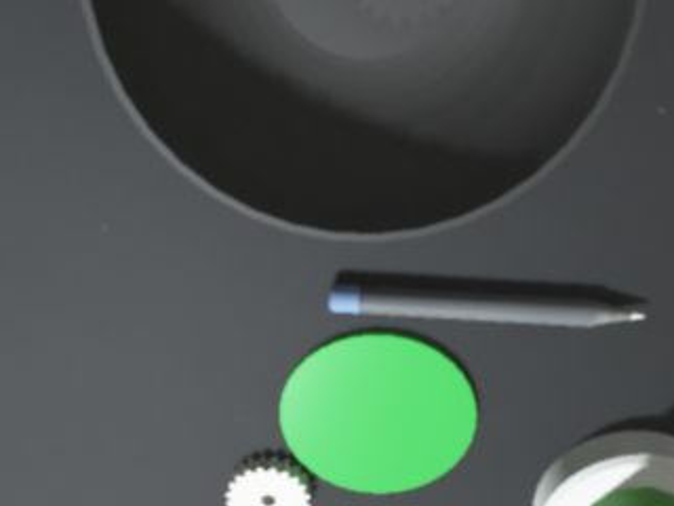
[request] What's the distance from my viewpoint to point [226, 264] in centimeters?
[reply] It's about 39.5 cm away.
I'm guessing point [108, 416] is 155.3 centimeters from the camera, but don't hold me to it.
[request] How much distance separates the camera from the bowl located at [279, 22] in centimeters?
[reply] 34.1 cm.
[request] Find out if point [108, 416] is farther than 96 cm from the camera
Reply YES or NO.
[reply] NO
